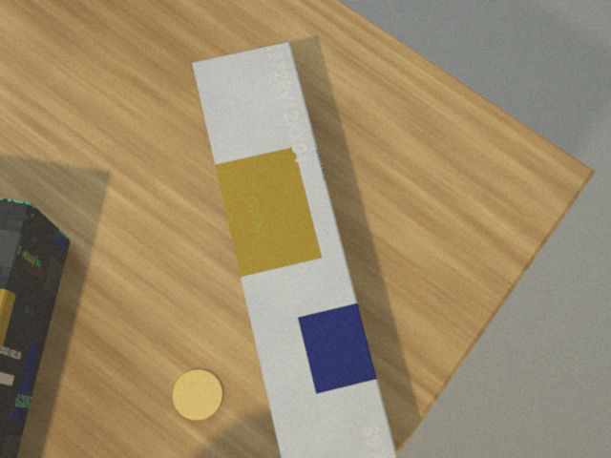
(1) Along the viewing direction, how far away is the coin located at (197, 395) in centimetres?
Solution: 36.7 centimetres
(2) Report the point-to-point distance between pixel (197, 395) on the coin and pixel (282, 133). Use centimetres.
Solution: 11.9 centimetres
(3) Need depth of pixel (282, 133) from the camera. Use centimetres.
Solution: 36 centimetres
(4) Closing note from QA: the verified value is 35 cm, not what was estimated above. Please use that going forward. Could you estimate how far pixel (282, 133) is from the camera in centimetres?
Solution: 35 centimetres
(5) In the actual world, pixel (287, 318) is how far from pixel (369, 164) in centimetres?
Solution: 9.2 centimetres
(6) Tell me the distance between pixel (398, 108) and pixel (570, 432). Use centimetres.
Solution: 83.7 centimetres
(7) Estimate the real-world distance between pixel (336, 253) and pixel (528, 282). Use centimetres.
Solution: 87 centimetres
